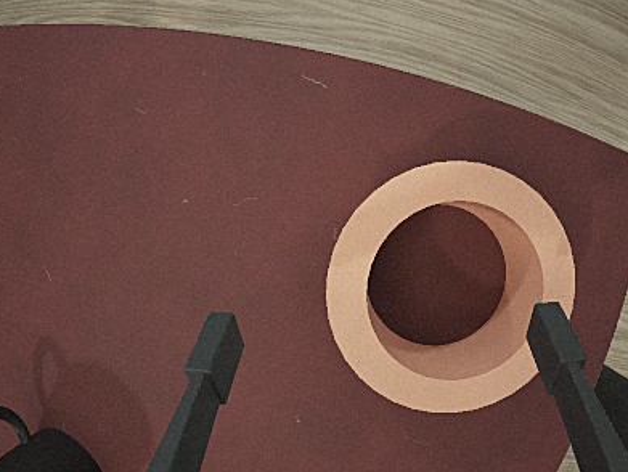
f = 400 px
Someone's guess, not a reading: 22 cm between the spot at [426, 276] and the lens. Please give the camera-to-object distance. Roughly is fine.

Measured from the camera, the spot at [426, 276] is 20 cm away.

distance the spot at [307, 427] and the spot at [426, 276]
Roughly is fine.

The distance from the spot at [307, 427] to the spot at [426, 276] is 11 cm.

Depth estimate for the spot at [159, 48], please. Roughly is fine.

Seen from the camera, the spot at [159, 48] lies at a depth of 21 cm.

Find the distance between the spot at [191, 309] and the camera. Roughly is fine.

The camera is separated from the spot at [191, 309] by 22 cm.

